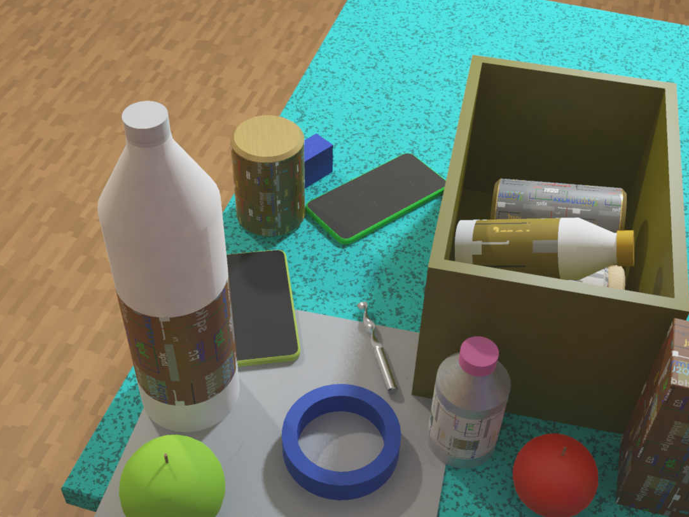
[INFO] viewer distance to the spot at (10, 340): 75 inches
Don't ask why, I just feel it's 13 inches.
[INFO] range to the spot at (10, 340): 75 inches
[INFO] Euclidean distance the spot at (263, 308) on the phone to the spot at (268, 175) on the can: 5 inches
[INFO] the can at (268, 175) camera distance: 36 inches
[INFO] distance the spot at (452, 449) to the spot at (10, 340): 54 inches
